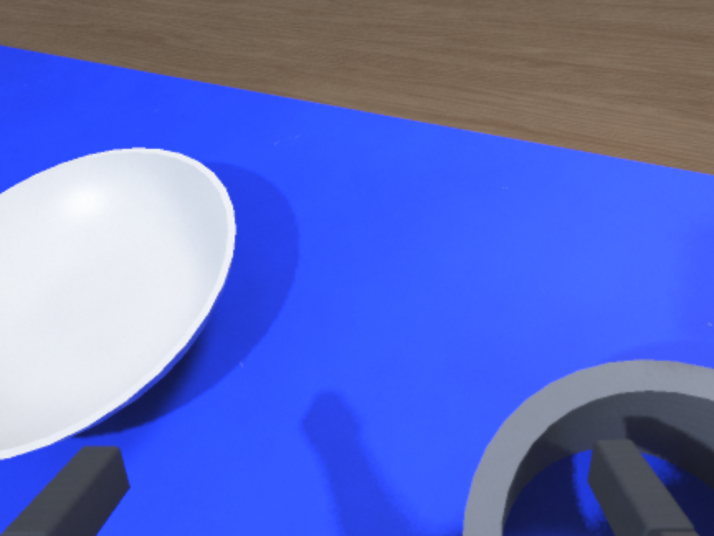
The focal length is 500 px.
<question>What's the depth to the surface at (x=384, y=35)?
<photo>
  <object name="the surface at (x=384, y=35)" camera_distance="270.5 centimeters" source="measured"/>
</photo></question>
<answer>270.5 centimeters</answer>
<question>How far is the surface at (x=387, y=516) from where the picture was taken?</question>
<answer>about 21.5 centimeters</answer>
